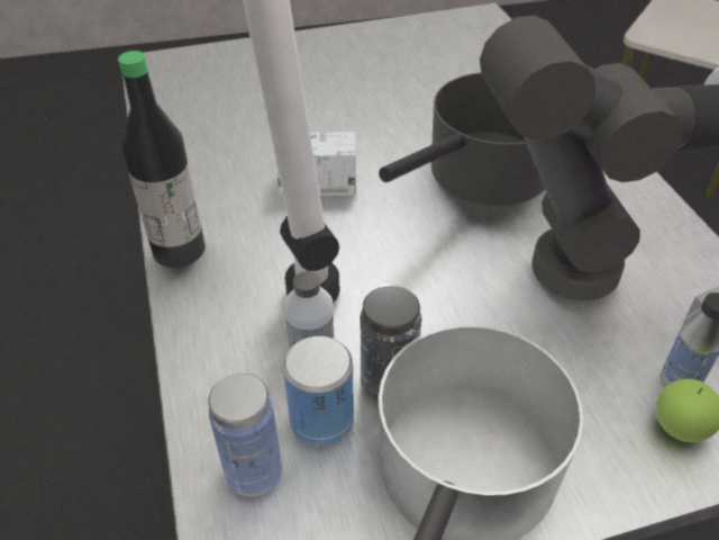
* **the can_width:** 70 millimeters
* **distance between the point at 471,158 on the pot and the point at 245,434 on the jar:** 562 millimeters
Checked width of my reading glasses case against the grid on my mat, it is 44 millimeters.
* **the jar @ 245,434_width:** 58 millimeters
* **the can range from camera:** 742 millimeters
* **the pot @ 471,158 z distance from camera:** 1064 millimeters
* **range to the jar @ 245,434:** 687 millimeters
